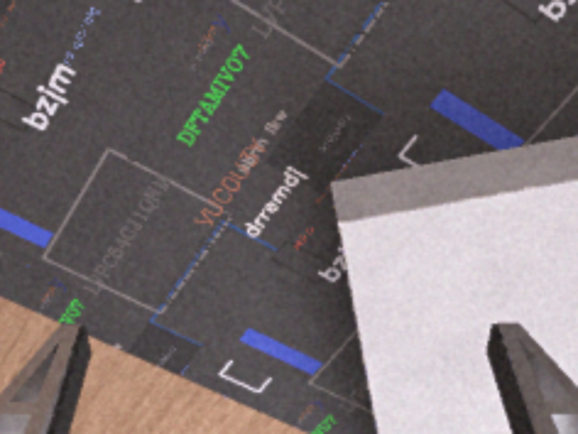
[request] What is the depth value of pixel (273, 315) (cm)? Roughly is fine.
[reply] 44 cm
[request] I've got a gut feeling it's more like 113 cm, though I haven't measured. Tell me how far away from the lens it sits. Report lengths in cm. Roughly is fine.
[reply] 44 cm
